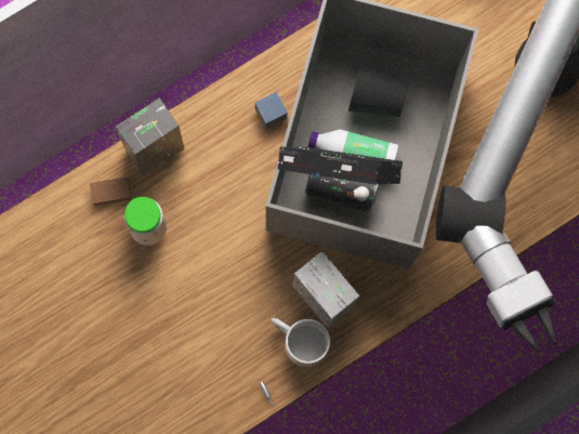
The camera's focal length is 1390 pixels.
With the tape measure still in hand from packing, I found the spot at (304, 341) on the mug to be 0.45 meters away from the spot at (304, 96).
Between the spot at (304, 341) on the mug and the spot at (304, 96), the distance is 0.45 meters.
